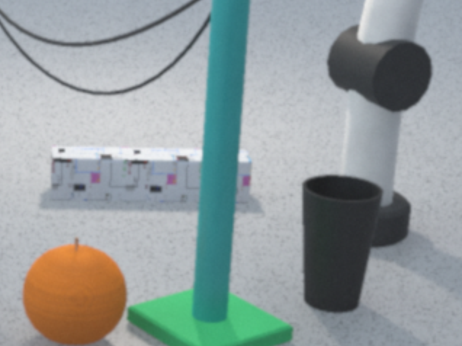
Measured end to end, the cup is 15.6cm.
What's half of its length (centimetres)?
7.8cm.
